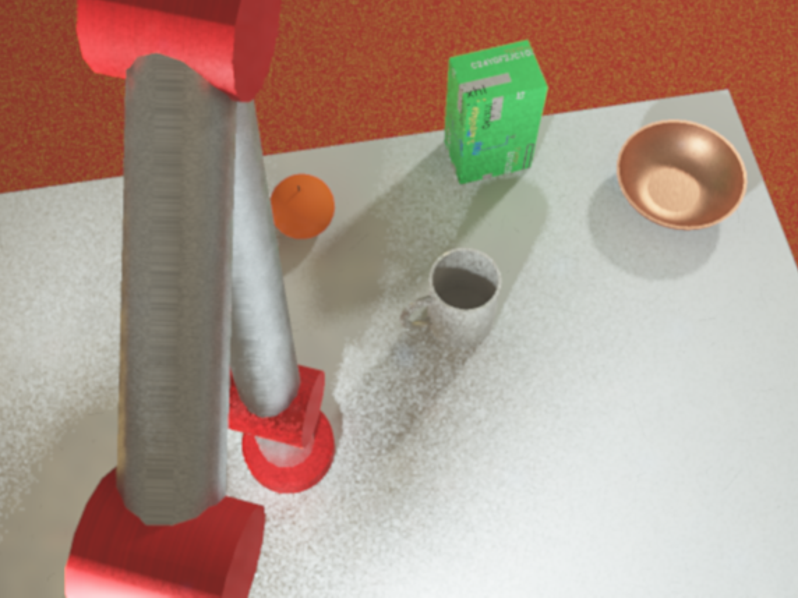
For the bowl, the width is 149 mm.
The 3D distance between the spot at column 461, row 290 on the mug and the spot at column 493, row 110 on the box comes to 210 mm.
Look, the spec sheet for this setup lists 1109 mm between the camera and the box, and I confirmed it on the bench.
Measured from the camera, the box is 1109 mm away.
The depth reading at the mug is 1165 mm.
